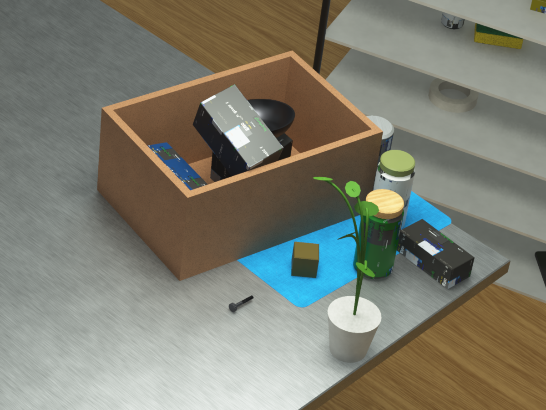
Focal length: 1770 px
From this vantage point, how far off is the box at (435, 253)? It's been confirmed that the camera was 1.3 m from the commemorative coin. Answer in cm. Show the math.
Actual size ≈ 6.8 cm
Edge pixels: (422, 270), (447, 237)
Size in the image = √((447 − 422)² + (270 − 237)²) = 41 px
Distance from the camera = focal length × actual size ÷ size in the image = 1770 × 6.8 ÷ 41 = 293.6 cm
